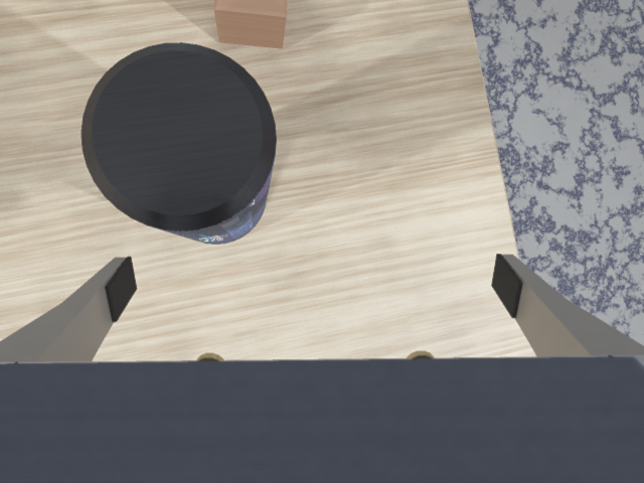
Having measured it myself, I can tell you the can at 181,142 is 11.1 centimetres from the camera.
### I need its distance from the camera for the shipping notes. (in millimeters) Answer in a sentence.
The range from the camera to the can at 181,142 is 111mm.

